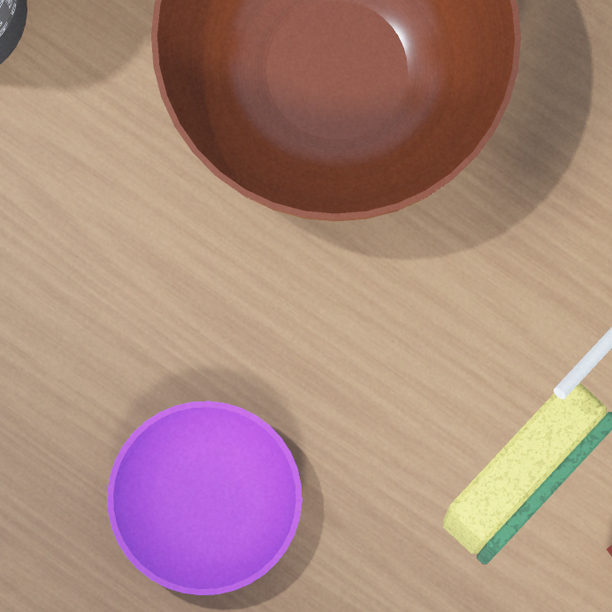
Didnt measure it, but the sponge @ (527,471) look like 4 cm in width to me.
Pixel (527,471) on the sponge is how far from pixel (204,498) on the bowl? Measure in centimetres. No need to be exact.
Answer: 34
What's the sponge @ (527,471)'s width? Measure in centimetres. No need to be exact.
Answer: 3
